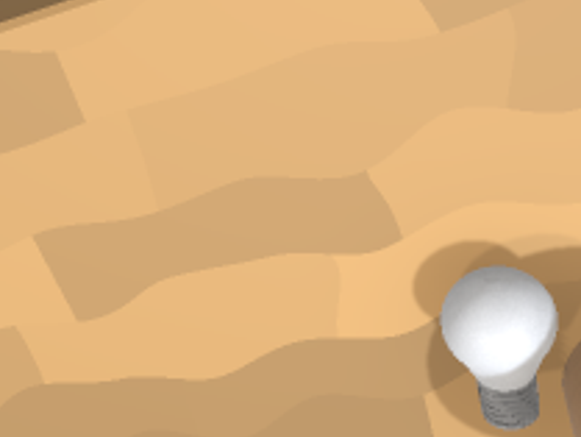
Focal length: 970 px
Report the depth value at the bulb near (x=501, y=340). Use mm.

276

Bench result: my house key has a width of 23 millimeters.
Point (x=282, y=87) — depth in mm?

265

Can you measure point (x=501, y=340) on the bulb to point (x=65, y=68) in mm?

139

